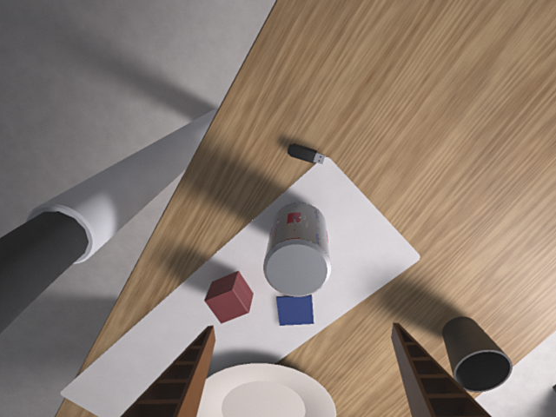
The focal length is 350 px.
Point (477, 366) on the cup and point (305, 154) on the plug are 412 mm apart.
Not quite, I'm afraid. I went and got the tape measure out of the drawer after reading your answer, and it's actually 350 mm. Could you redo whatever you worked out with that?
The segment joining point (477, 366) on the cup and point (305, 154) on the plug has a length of 350 mm.
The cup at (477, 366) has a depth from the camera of 423 mm.
